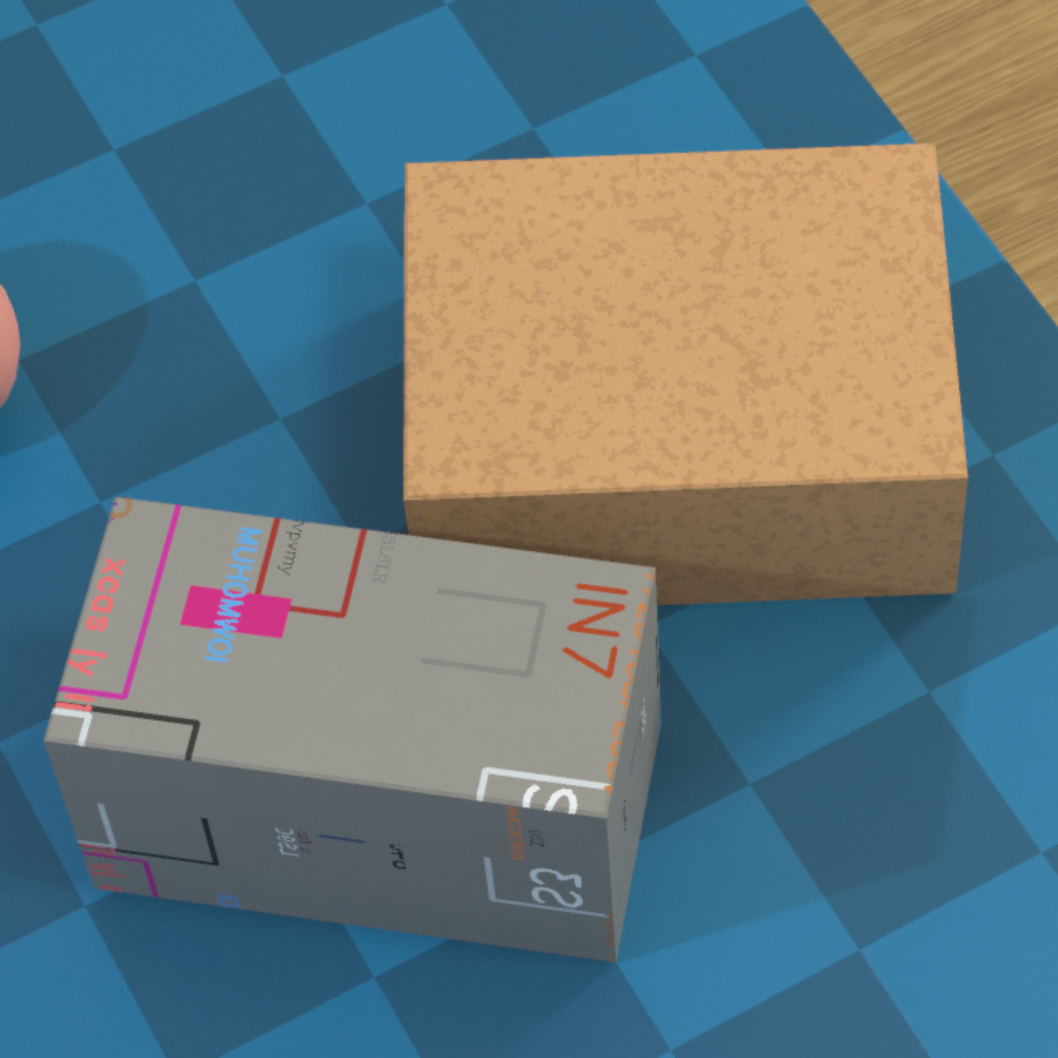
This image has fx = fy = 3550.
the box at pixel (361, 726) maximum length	14.1 centimeters
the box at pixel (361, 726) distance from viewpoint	77.9 centimeters
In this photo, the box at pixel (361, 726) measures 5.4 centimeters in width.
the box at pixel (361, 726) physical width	5.4 centimeters
